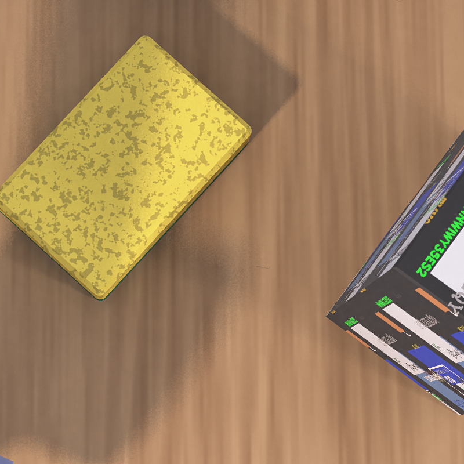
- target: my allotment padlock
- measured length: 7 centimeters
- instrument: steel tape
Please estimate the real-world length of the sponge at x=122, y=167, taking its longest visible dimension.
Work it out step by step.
Depth ≈ 62.5 cm
Edges: (44, 252), (200, 82)
Size in pixels = √((200 − 44)² + (252 − 82)²) = 231 px
Focal length ≈ 1650 px
Actual size = depth × size in pixels ÷ focal length = 62.5 × 231 ÷ 1650 = 8.8 cm
